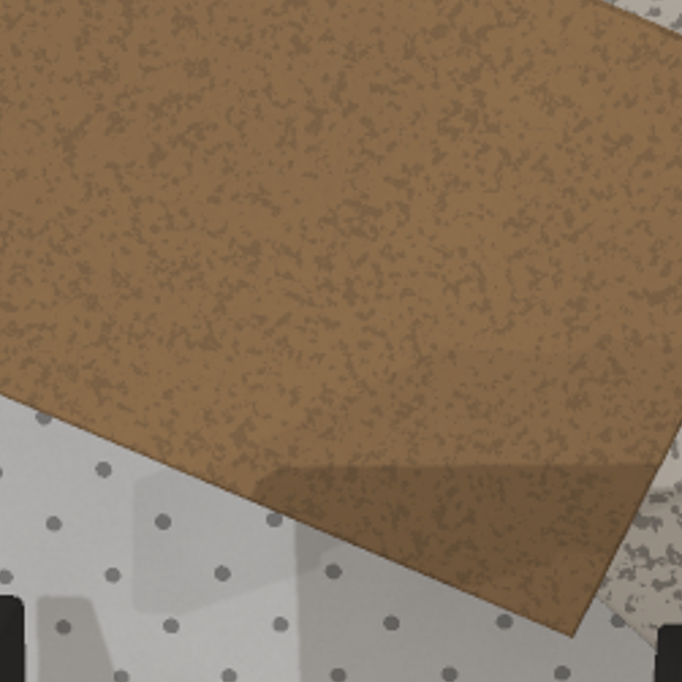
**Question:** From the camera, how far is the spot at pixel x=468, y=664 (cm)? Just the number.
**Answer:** 14

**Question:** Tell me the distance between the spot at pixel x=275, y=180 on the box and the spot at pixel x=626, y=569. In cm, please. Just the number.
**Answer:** 8

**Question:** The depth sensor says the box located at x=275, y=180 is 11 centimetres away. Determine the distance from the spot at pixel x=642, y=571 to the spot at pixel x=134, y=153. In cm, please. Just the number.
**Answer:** 9

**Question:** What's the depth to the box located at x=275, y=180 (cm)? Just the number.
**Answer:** 11

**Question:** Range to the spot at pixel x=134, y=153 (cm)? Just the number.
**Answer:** 11

